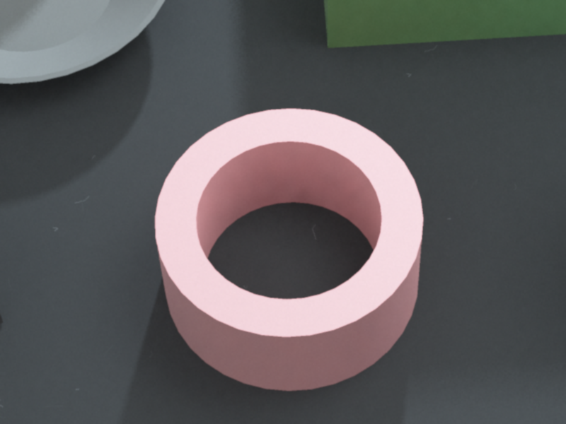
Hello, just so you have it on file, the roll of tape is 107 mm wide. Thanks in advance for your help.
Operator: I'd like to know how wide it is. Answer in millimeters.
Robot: 107 mm
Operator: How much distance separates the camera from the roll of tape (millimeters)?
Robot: 750 mm
